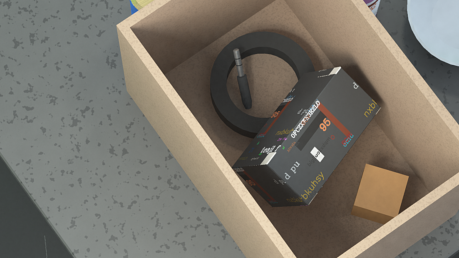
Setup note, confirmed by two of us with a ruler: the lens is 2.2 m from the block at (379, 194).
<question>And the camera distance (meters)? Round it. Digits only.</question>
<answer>2.2</answer>
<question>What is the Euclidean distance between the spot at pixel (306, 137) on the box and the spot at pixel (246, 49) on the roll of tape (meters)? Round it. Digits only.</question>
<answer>0.2</answer>
